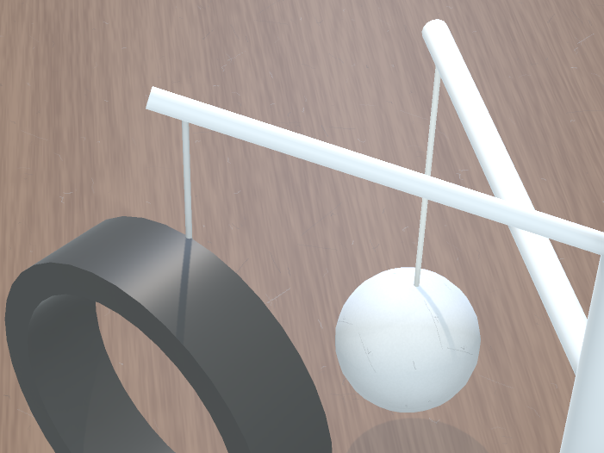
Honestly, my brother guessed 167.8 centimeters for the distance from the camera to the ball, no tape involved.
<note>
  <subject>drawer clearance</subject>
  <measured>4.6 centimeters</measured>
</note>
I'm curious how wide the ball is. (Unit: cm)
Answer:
Approximately 5.5 centimeters
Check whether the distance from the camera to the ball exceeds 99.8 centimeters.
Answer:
No
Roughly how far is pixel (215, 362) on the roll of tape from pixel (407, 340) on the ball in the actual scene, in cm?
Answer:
Approximately 22.9 centimeters
